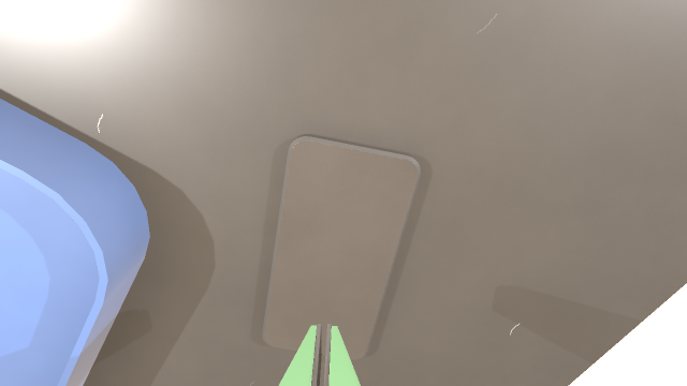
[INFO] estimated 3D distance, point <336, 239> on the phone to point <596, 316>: 18.2 centimetres.
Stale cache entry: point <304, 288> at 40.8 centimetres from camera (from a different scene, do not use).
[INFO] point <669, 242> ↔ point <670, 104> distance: 8.6 centimetres.
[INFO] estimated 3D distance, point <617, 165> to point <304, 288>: 19.2 centimetres.
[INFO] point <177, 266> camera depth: 24 centimetres.
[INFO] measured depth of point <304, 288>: 23.5 centimetres.
